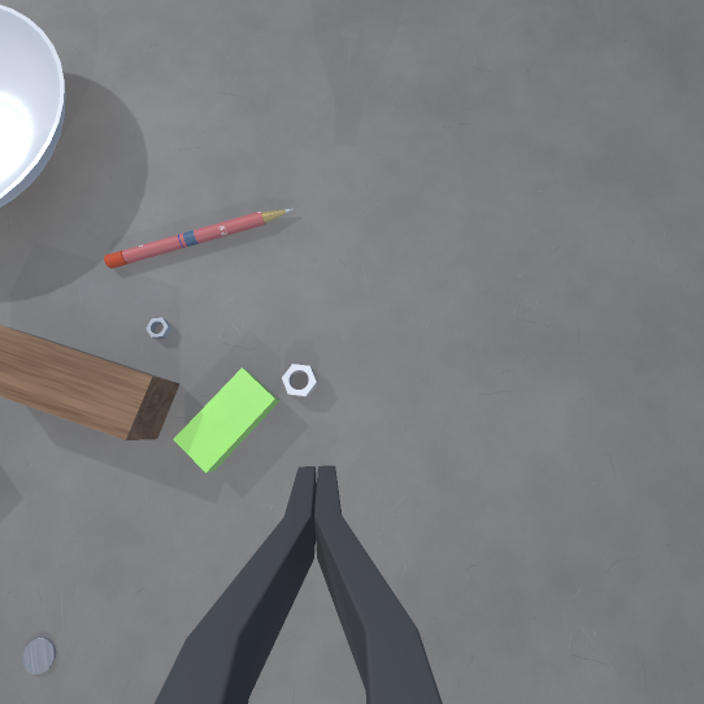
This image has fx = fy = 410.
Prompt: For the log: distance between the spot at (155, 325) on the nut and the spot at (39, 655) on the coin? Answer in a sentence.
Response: The distance from the spot at (155, 325) on the nut to the spot at (39, 655) on the coin is 203 millimetres.

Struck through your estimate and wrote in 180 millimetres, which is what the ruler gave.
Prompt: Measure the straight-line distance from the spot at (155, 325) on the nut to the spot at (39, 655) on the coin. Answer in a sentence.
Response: The straight-line distance between the spot at (155, 325) on the nut and the spot at (39, 655) on the coin is 180 millimetres.

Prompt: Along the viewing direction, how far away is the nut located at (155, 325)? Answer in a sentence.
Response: The depth of the nut located at (155, 325) is 242 millimetres.

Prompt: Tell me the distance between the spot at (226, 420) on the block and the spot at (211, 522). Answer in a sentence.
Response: Going straight from the spot at (226, 420) on the block to the spot at (211, 522) covers 57 millimetres.

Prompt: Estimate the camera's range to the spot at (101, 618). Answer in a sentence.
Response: Along the camera's viewing axis, the spot at (101, 618) is 215 millimetres out.

